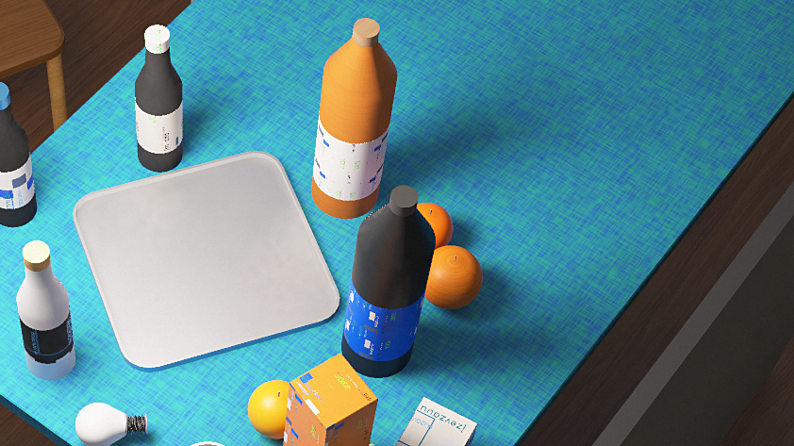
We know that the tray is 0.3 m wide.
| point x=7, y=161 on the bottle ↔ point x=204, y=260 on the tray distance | 0.29 m |
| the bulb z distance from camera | 2.06 m |
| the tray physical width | 0.3 m |
